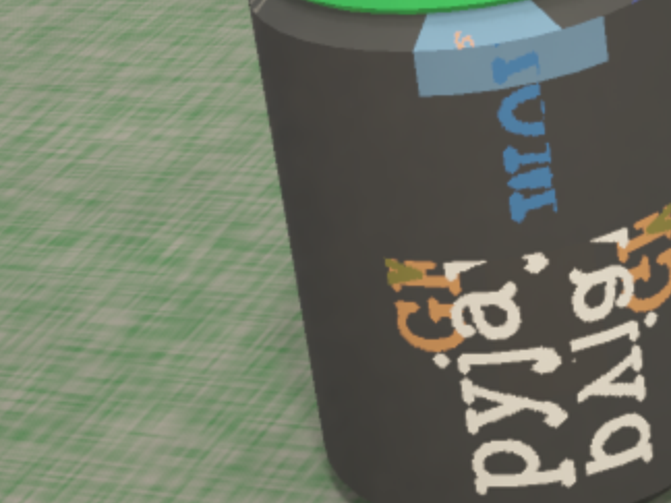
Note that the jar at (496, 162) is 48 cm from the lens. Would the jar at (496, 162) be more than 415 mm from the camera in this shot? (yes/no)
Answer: yes
